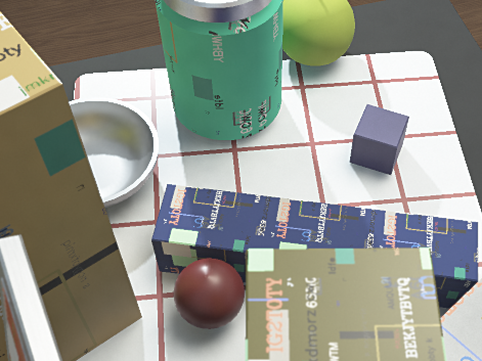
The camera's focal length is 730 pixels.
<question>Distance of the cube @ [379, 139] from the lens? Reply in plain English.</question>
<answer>49.6 centimetres.</answer>
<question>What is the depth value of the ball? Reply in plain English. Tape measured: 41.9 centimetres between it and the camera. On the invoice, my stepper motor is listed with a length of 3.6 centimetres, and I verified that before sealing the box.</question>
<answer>I'll go with the given 41.9 centimetres.</answer>
